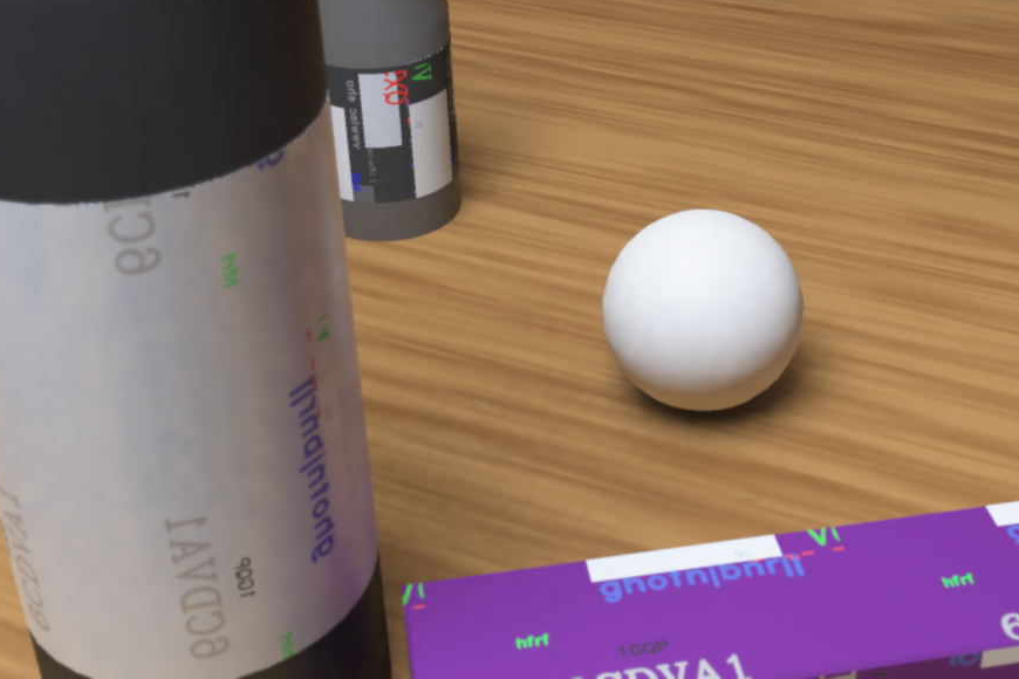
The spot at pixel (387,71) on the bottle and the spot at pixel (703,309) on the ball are 150 mm apart.
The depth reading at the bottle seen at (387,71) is 524 mm.
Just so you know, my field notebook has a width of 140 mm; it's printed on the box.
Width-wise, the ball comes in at 55 mm.
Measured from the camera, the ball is 435 mm away.
